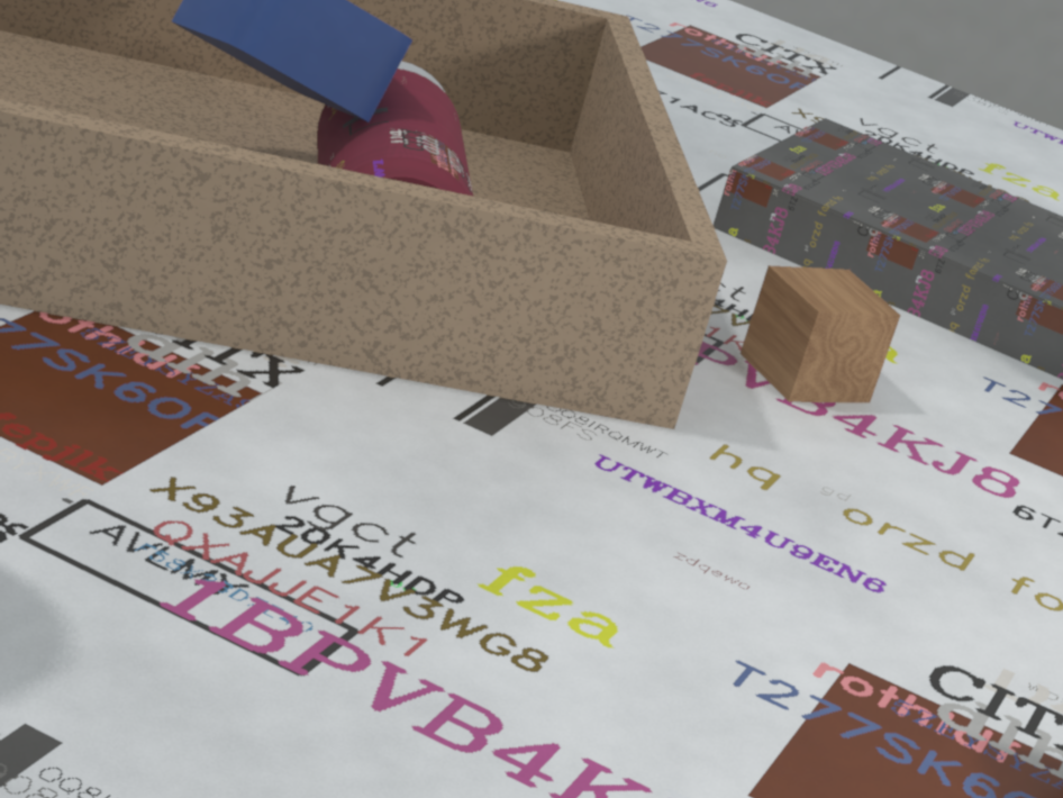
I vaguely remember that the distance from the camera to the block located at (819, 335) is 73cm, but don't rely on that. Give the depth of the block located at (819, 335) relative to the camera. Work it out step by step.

Physical size ~ 5.9 cm
Edge pixels: (753, 314), (884, 357)
Apparent size = sqrt((884 - 753)**2 + (357 - 314)**2) = 138 px
Focal length ~ 2350 px
Depth = focal length * physical size / apparent size = 2350 * 5.9 / 138 = 100.5 cm
